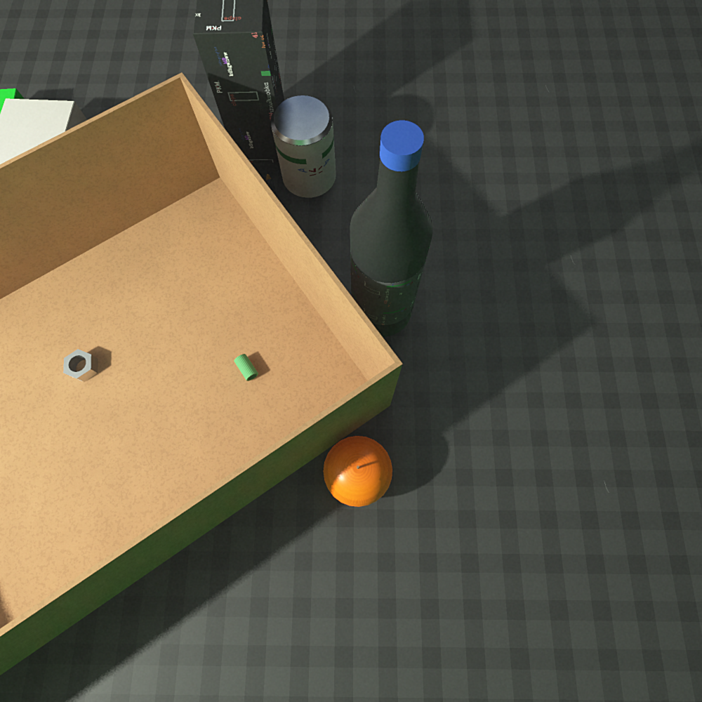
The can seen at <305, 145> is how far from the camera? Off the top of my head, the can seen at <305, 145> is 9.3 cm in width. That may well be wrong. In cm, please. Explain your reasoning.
Physical size ≈ 7.0 cm
Edge pixels: (276, 148), (333, 145)
Apparent size = √((333 − 276)² + (148 − 145)²) = 57 px
Focal length ≈ 500 px
Depth = focal length × physical size ÷ apparent size = 500 × 7.0 ÷ 57 = 61.4 cm
